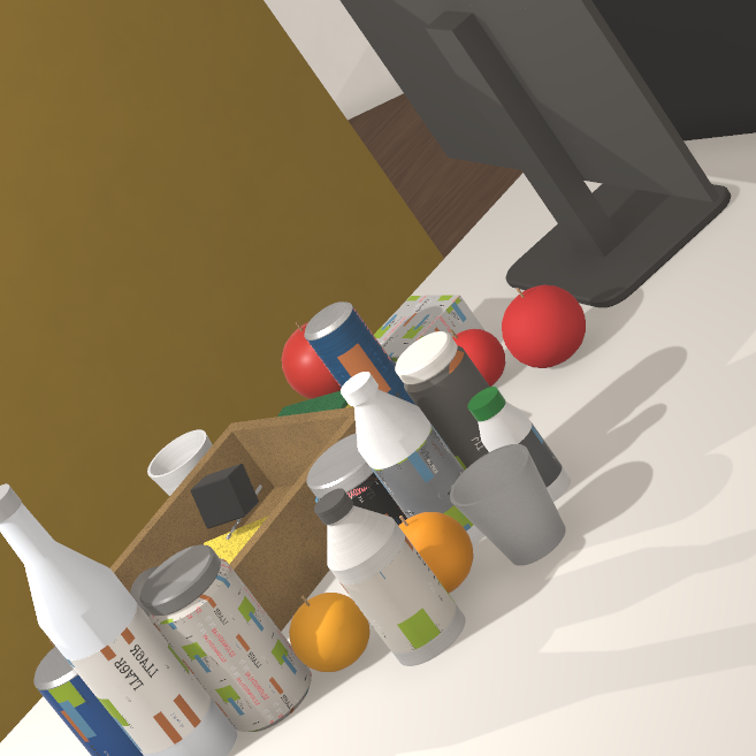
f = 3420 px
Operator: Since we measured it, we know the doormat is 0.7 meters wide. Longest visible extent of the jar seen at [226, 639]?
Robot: approx. 0.17 meters
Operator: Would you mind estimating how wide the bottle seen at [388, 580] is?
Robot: approx. 0.07 meters
